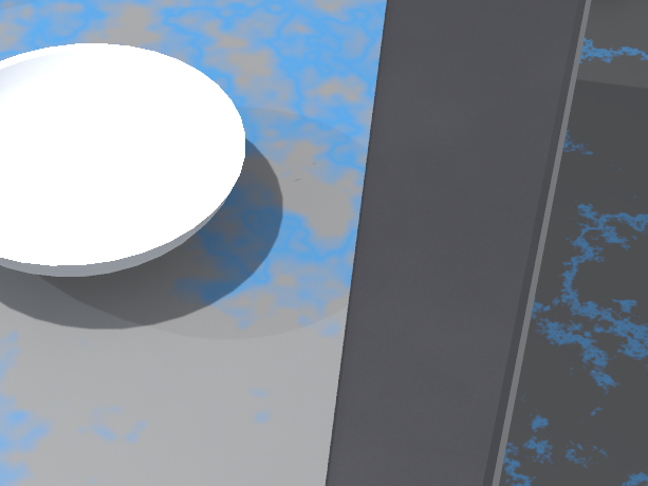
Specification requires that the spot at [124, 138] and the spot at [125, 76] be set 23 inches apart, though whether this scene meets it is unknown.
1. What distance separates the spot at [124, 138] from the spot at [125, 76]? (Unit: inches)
about 0.7 inches
